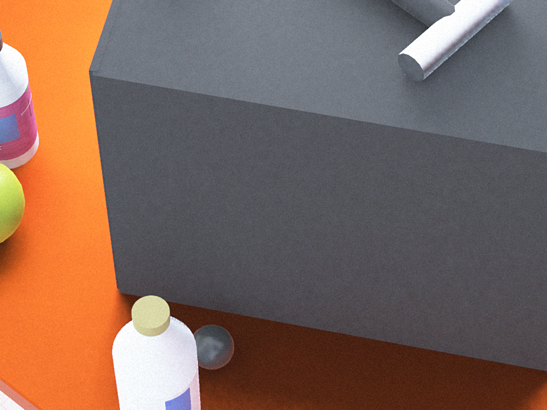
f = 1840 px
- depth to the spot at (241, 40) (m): 1.44
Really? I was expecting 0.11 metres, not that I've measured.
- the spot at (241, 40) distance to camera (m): 1.44
